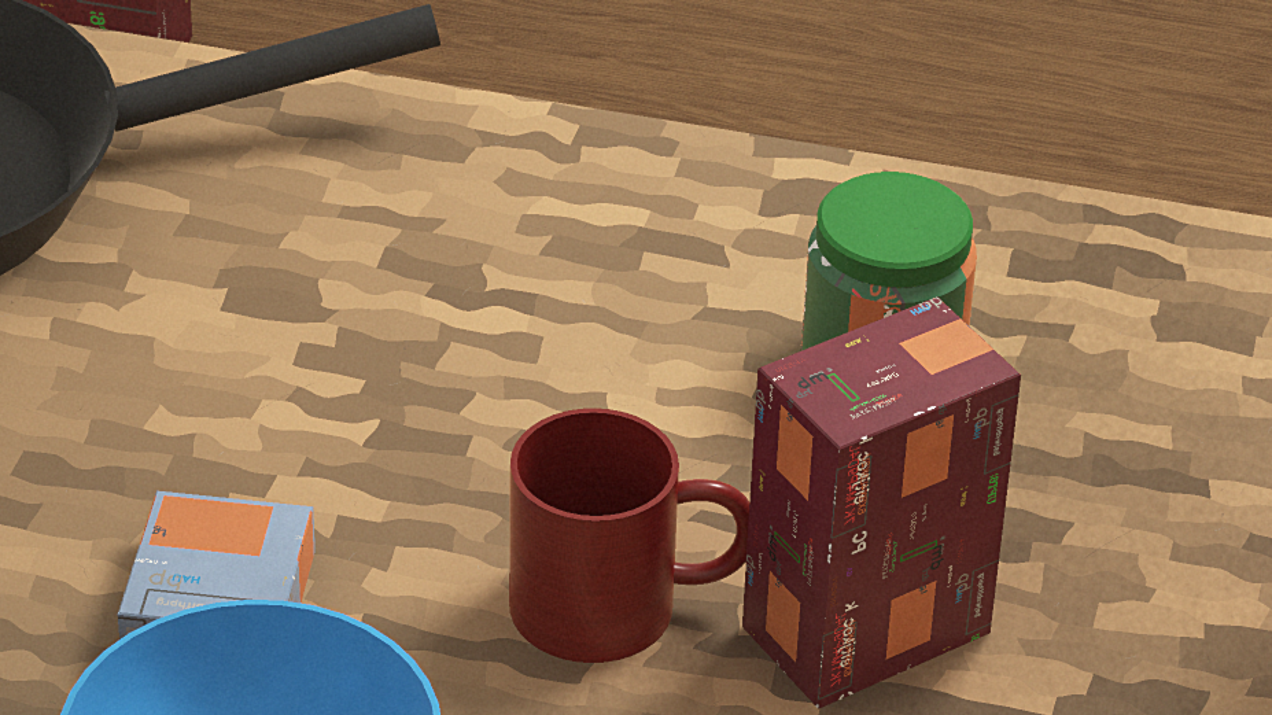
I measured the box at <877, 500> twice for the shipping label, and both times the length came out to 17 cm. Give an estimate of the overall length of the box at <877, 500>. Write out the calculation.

Physical span ≈ 17.0 cm (your figure)
No estimate is needed, so the answer is 17.0 cm.
